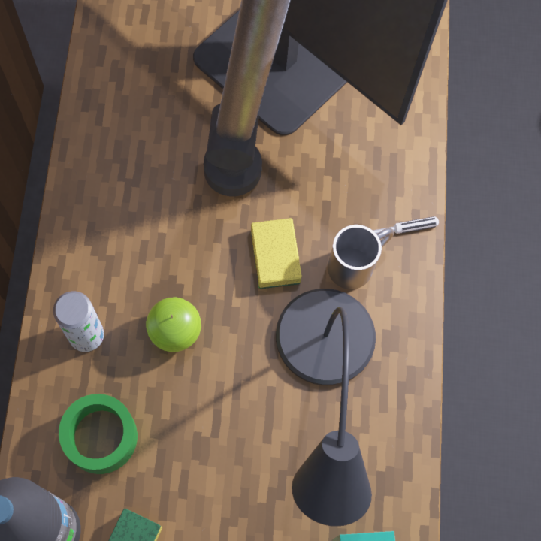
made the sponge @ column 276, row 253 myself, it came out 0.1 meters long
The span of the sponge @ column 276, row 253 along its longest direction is 0.1 meters.
